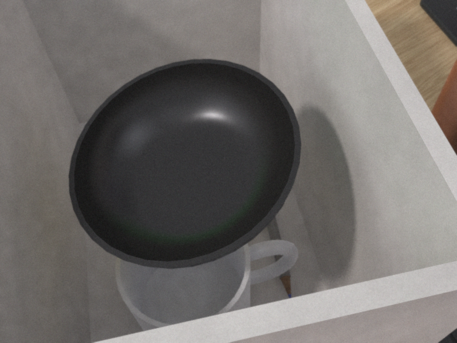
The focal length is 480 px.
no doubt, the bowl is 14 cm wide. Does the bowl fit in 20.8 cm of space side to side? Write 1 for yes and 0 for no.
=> 1
